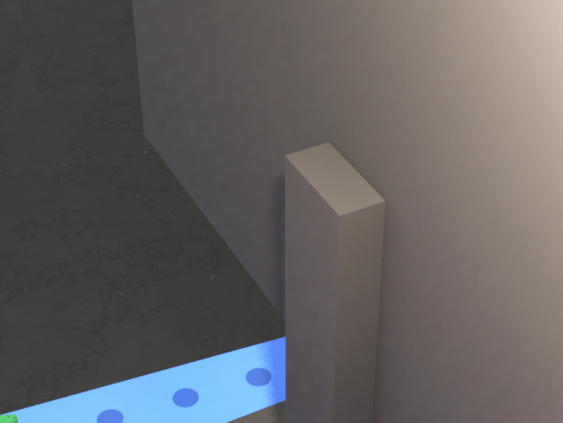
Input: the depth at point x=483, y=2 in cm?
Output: 45.2
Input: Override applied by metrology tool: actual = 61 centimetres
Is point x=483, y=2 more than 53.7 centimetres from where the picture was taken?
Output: yes
